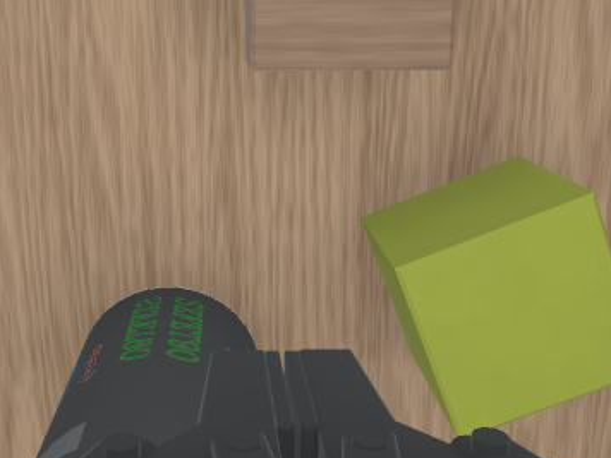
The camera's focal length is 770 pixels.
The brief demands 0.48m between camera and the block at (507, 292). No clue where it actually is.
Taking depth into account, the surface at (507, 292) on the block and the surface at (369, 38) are 0.08m apart.
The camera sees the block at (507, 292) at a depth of 0.23m.
